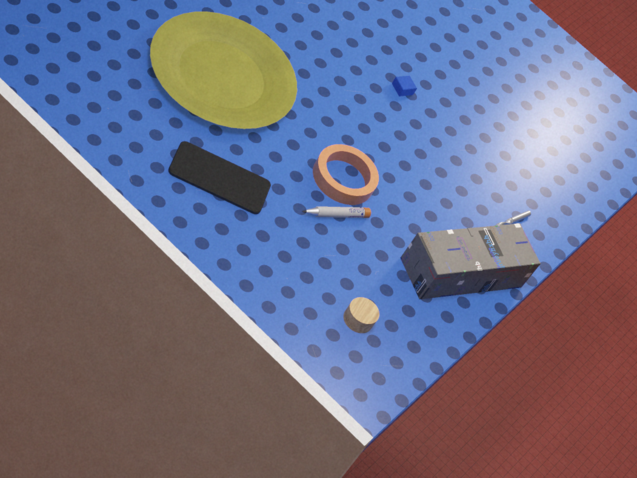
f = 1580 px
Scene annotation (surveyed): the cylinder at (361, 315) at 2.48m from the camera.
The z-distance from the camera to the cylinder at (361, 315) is 2.48m.
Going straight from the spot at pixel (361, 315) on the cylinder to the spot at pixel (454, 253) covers 0.2m.
